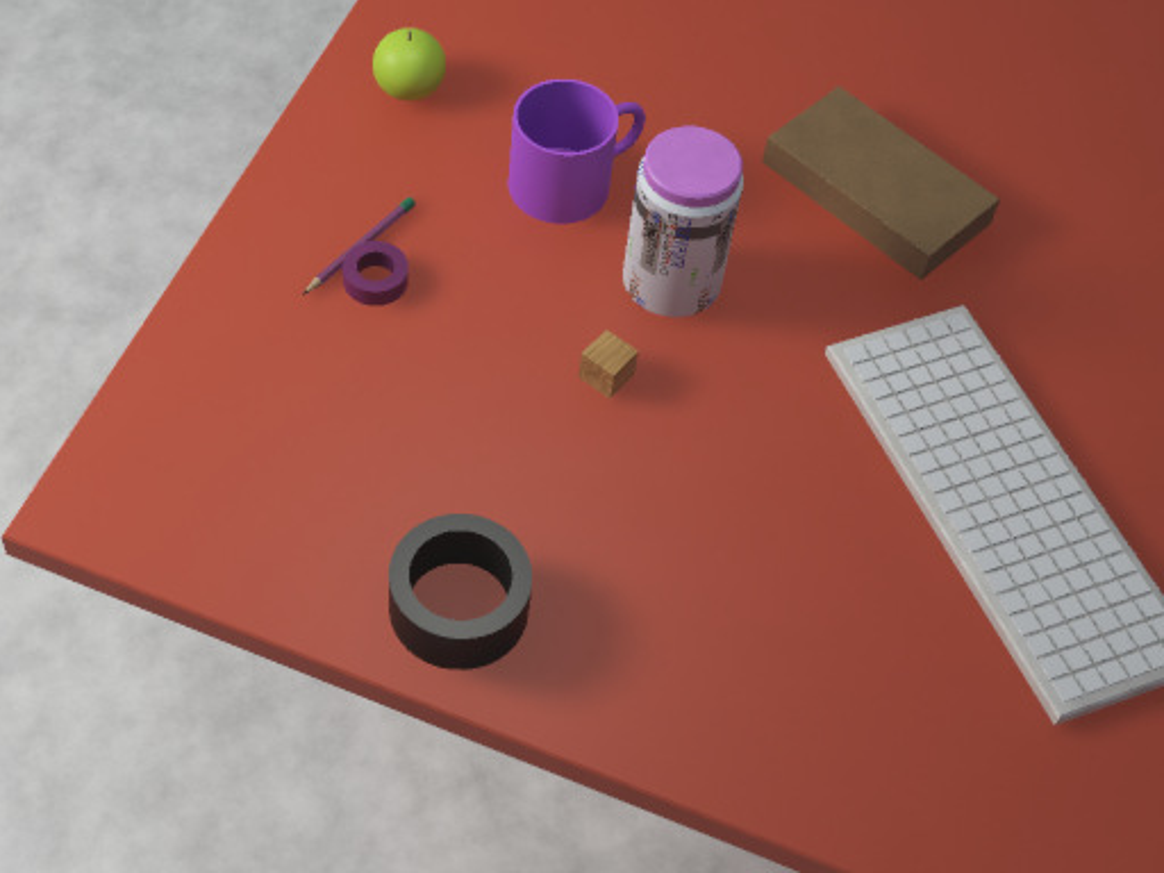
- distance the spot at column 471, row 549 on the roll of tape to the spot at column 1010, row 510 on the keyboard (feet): 1.4
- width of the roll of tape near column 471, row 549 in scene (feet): 0.3
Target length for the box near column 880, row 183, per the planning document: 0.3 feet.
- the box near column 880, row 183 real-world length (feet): 0.6
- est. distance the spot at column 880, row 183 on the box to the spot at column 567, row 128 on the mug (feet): 0.9
